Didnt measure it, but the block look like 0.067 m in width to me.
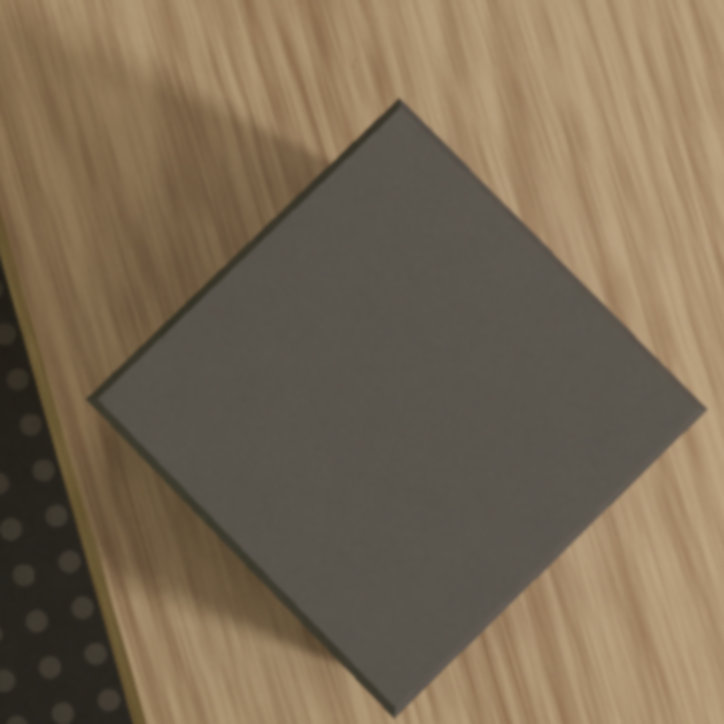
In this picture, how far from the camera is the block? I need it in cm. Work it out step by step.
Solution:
Real size ≈ 5.0 cm
Edge pixels: (241, 558), (551, 252)
Size in the image = √((551 − 241)² + (558 − 252)²) = 436 px
Focal length ≈ 1660 px
Depth = focal length × real size ÷ size in the image = 1660 × 5.0 ÷ 436 = 19.0 cm
